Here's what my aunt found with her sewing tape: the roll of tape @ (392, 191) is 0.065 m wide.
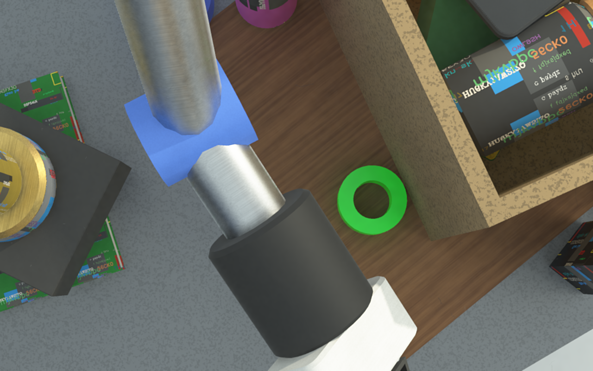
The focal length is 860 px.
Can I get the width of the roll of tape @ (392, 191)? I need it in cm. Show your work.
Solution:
True span ≈ 6.5 cm (given)
So the width is 6.5 cm.
